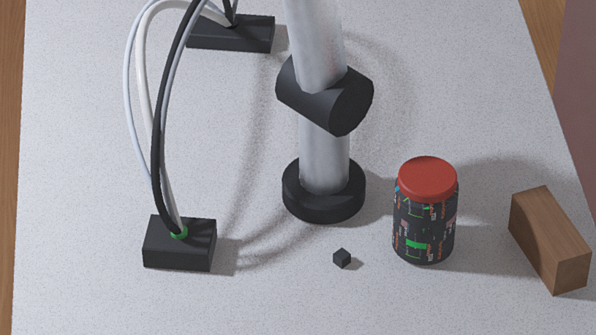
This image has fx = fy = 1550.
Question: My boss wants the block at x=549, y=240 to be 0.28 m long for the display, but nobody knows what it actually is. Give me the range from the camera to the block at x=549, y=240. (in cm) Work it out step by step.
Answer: Physical size ≈ 14.5 cm
Endpoints: (518, 192), (581, 287)
Apparent size = √((581 − 518)² + (287 − 192)²) = 114 px
Distance from the camera = focal length × physical size ÷ apparent size = 1550 × 14.5 ÷ 114 = 197.1 cm
